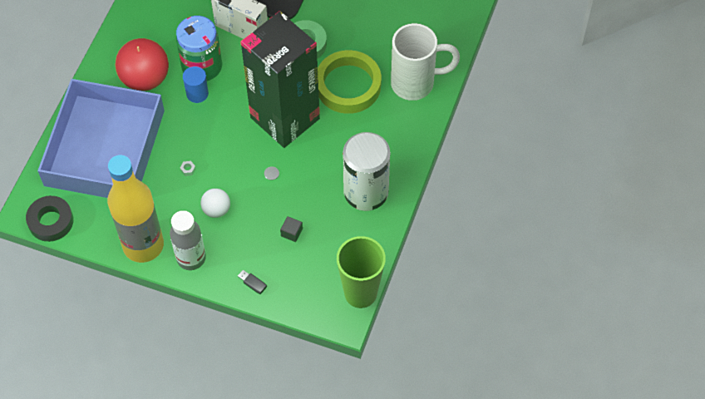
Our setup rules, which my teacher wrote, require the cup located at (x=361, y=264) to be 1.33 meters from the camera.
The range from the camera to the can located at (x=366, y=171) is 1.96 meters.
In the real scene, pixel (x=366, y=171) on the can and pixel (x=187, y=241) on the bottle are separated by 0.27 meters, point to point.
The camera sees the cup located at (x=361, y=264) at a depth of 1.98 meters.
